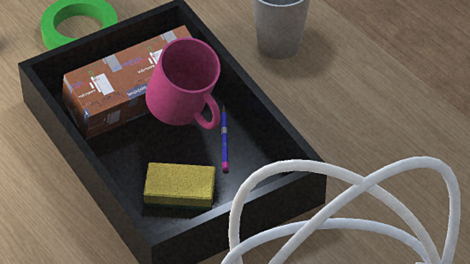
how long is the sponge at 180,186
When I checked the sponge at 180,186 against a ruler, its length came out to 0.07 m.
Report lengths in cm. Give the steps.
Physical span = 7.0 cm (your figure)
No estimate is needed, so the answer is 7.0 cm.
